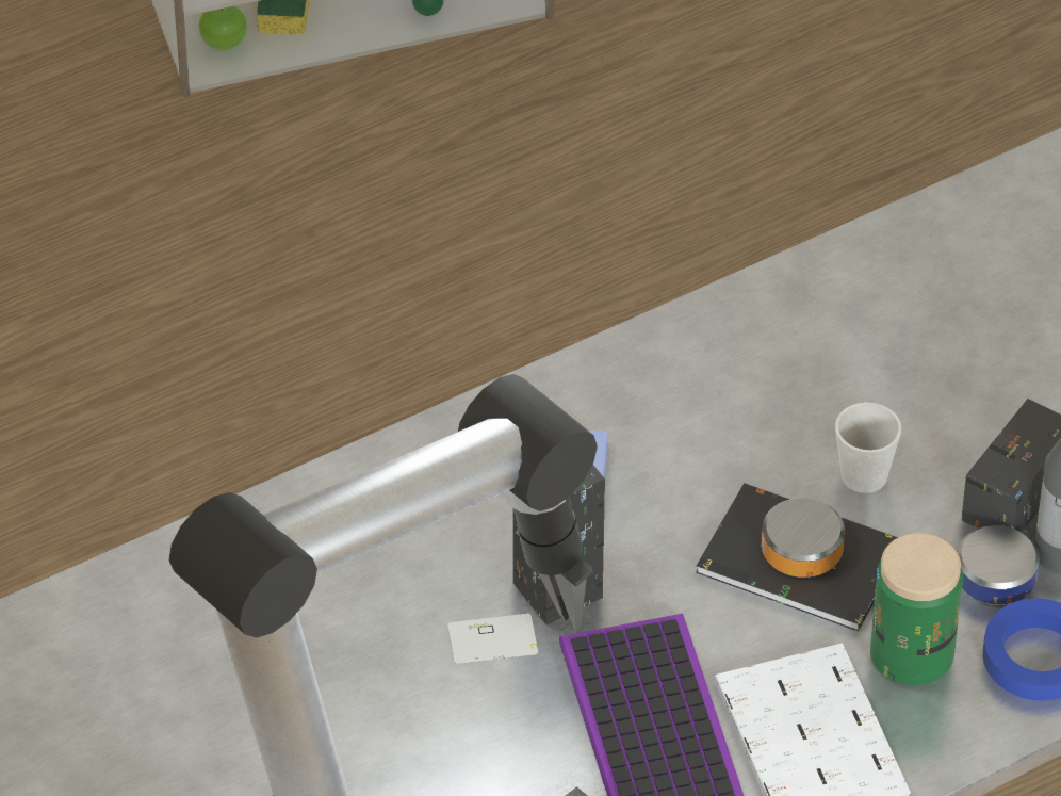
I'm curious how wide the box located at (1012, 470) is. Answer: In reality, the box located at (1012, 470) is 7 centimeters wide.
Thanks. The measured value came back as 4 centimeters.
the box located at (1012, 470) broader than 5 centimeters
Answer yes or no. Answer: No.
